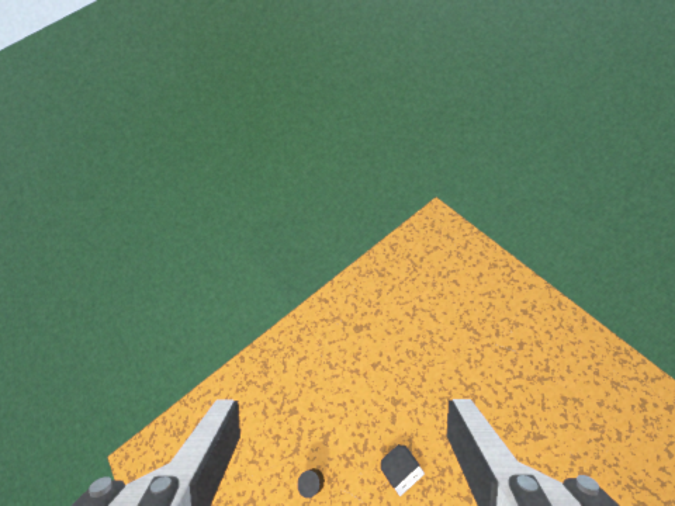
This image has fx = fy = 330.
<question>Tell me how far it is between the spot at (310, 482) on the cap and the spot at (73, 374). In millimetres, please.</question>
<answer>1530</answer>
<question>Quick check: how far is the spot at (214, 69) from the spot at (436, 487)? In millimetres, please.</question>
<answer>2643</answer>
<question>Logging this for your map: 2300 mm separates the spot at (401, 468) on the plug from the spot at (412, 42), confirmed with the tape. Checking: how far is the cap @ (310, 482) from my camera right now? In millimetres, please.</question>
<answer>330</answer>
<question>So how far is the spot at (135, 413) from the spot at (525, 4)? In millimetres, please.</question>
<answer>2939</answer>
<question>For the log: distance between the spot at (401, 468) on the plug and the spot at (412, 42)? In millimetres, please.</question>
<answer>2300</answer>
